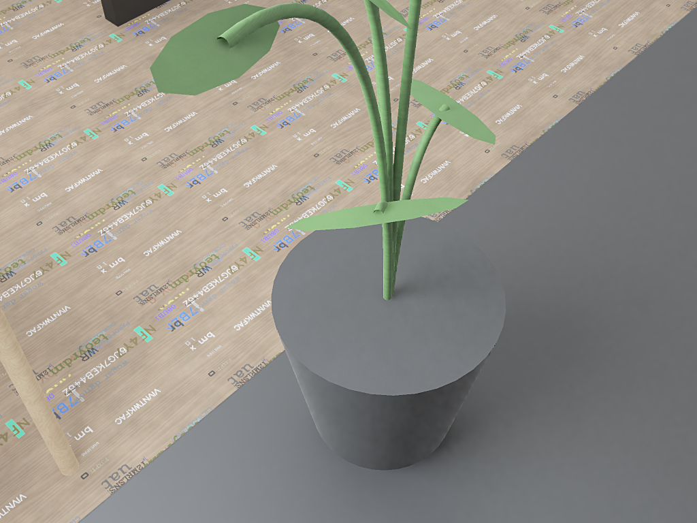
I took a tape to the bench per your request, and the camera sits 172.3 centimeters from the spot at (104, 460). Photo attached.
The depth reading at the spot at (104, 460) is 172.3 centimeters.
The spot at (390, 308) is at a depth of 55.1 centimeters.
